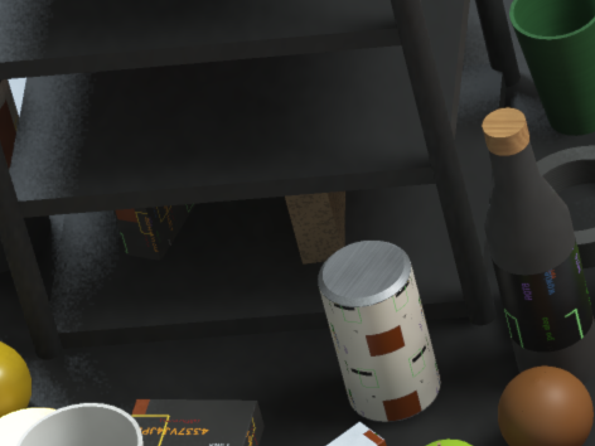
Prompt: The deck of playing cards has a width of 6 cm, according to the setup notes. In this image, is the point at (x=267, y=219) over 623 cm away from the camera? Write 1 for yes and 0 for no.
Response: 0

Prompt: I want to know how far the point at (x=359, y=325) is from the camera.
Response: 470 cm

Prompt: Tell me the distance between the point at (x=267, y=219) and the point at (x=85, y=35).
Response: 28 cm

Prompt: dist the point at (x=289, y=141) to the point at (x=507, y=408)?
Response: 26 cm

